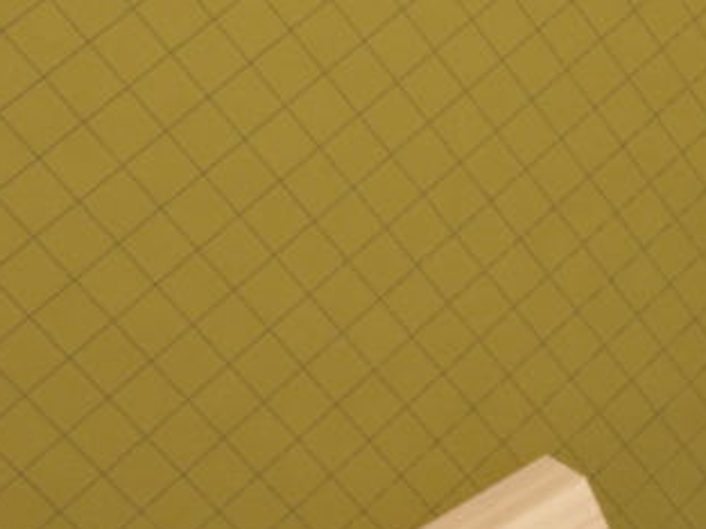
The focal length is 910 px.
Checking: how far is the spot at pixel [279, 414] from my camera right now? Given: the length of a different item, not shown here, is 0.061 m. 0.246 m
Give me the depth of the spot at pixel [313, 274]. 0.246 m
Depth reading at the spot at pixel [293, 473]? 0.247 m
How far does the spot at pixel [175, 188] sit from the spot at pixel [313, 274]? 0.042 m
